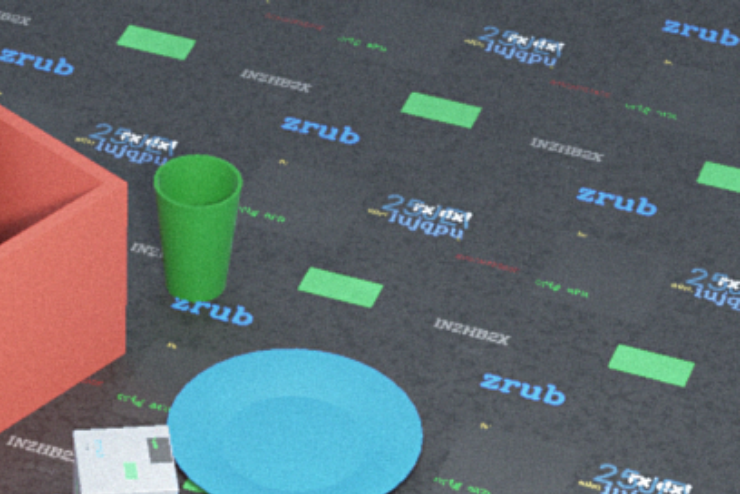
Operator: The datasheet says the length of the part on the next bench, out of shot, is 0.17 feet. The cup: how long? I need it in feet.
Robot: 0.4
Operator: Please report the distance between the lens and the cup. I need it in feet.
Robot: 10.8
